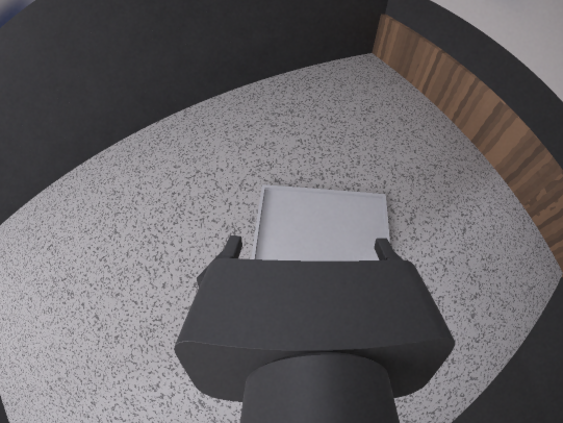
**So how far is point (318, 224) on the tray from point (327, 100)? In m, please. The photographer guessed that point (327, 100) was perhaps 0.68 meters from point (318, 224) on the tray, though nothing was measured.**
The distance is about 0.363 meters.

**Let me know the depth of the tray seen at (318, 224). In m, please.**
0.483 meters from the camera.

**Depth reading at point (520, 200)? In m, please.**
About 0.482 meters from the camera.

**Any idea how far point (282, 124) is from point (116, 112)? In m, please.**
Approximately 0.437 meters.

